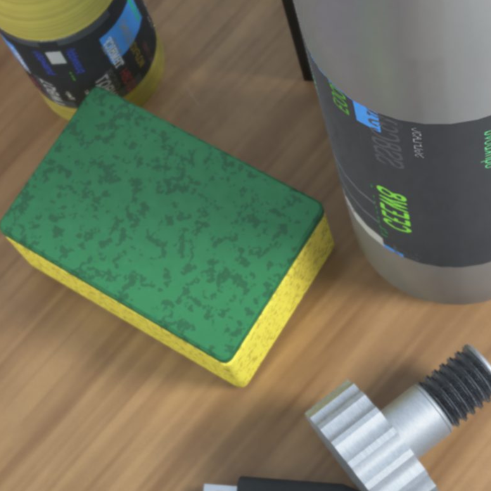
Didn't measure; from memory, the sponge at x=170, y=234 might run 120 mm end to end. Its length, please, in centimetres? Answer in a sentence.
The overall length of the sponge at x=170, y=234 works out to 10.3 cm.
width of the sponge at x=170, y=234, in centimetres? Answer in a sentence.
Measured across, the sponge at x=170, y=234 comes to 7 cm.
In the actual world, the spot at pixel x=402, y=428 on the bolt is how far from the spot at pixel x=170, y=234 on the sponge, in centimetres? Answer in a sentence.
The 3D distance between the spot at pixel x=402, y=428 on the bolt and the spot at pixel x=170, y=234 on the sponge comes to 10.2 cm.
